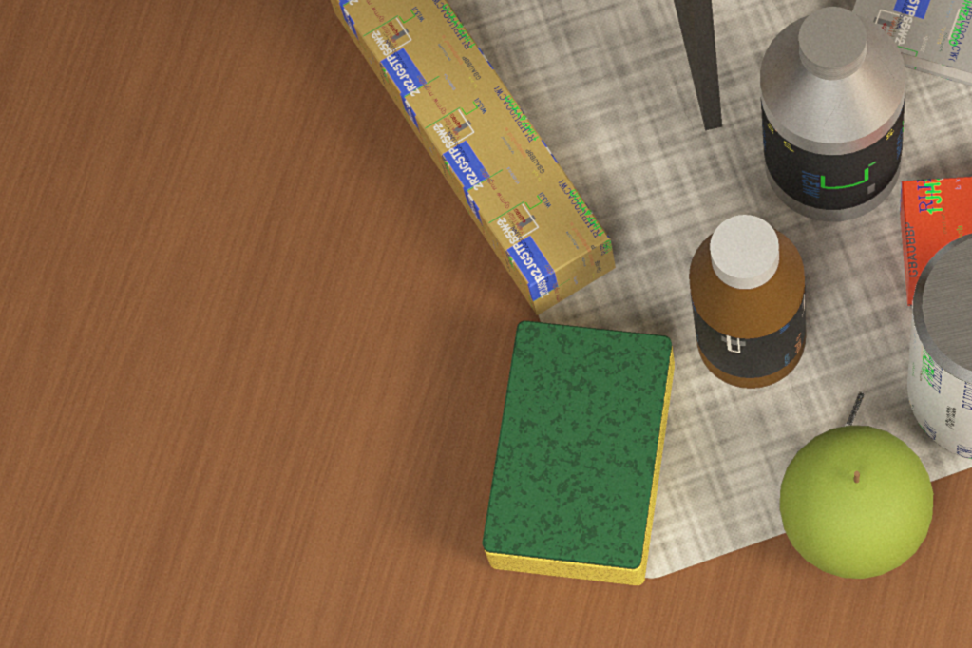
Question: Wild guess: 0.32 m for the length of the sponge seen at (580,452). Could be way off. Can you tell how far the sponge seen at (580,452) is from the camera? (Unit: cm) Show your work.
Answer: Physical span: about 11.6 cm
Edges: (561, 576), (596, 328)
Span in the image = sqrt((596 - 561)^2 + (576 - 328)^2) = 250 px
Focal length: about 2960 px
Distance from the camera = focal length * physical span / span in the image = 2960 * 11.6 / 250 = 137.3 cm
